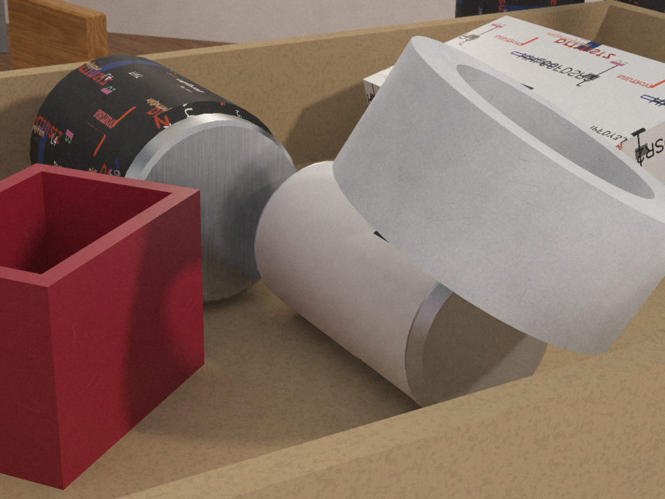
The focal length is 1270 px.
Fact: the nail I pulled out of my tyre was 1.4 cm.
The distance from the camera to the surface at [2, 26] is 378.2 cm.
